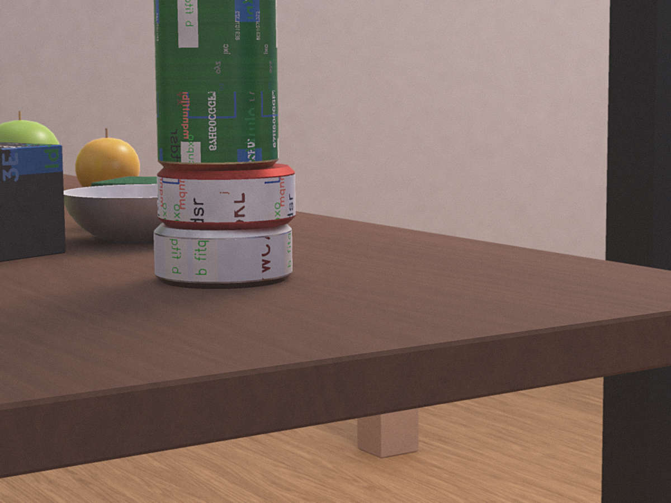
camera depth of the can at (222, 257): 82 centimeters
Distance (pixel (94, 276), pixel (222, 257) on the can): 10.5 centimeters
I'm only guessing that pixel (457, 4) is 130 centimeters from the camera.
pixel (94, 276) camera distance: 87.9 centimeters
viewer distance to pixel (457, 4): 445.6 centimeters
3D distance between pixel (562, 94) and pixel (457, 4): 44.5 centimeters
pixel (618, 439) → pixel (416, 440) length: 121.7 centimeters
